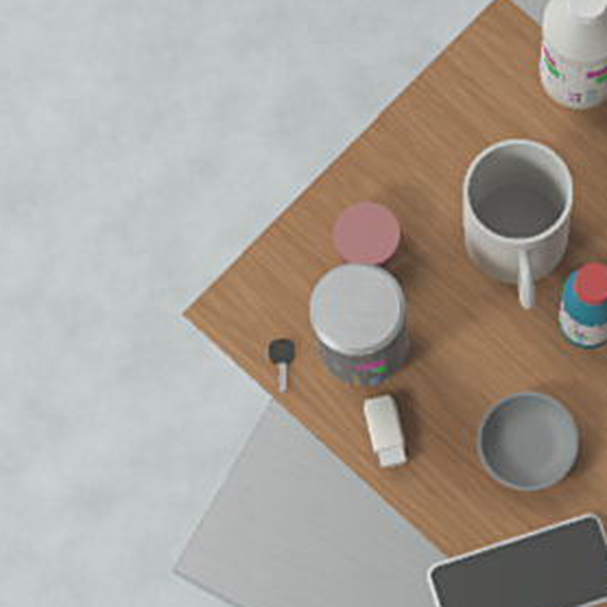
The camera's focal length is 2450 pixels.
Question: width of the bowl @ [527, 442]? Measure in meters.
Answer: 0.08

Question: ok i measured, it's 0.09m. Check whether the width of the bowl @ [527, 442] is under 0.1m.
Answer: yes

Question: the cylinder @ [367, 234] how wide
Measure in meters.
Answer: 0.06

